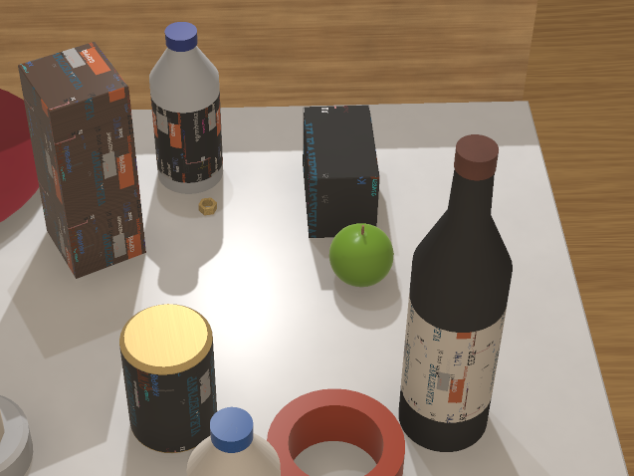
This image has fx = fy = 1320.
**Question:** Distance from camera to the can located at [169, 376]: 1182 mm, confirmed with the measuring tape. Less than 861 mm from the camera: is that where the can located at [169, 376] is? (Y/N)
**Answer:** N.

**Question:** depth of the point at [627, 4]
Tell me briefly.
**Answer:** 3657 mm.

